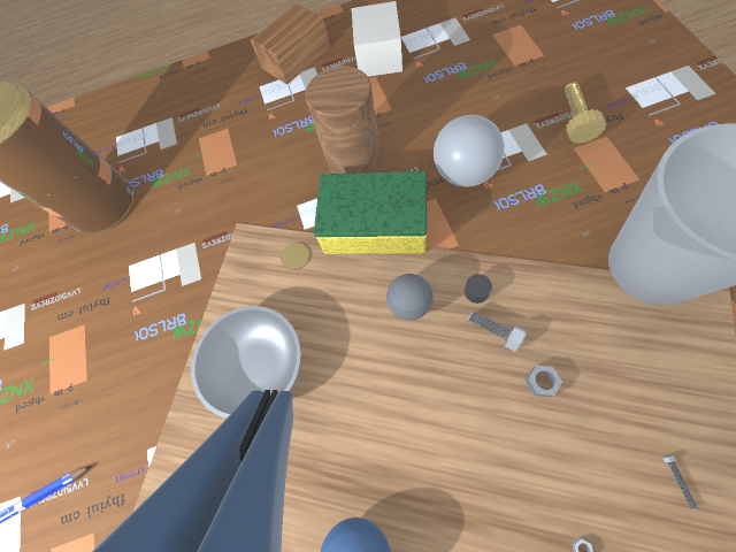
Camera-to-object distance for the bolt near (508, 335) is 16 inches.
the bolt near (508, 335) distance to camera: 16 inches
